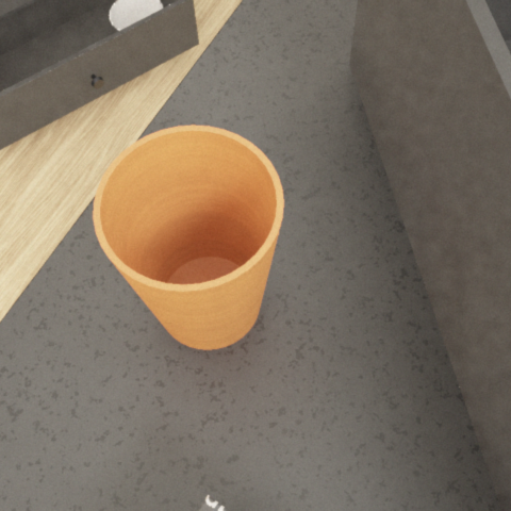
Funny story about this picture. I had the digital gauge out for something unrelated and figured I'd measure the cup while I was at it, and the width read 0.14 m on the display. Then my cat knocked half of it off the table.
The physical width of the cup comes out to 0.14 m.
